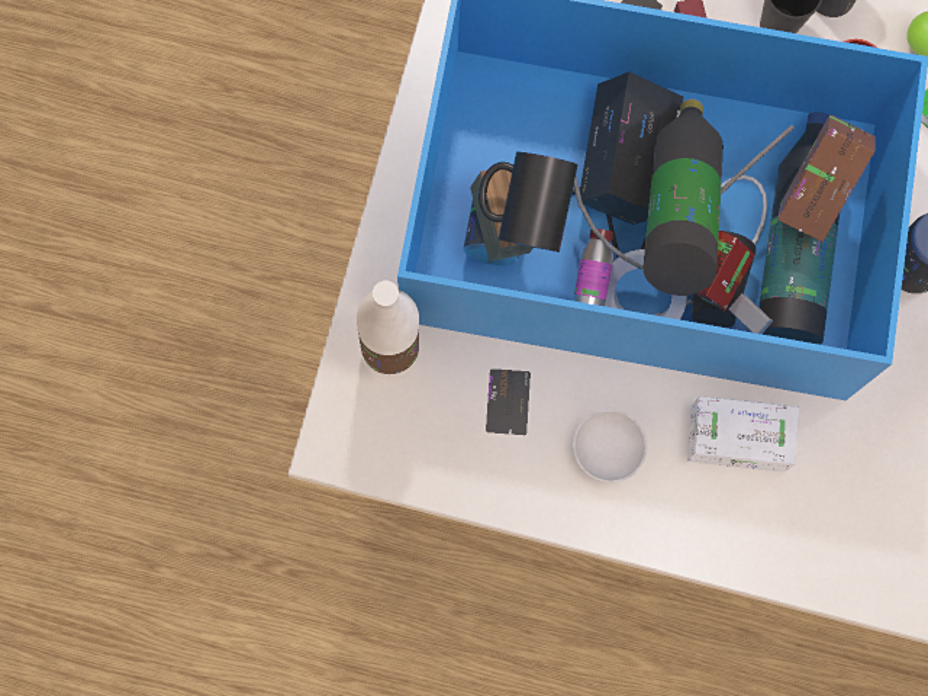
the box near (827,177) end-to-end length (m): 0.14
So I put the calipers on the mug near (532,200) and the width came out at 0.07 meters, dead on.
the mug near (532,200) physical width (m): 0.07
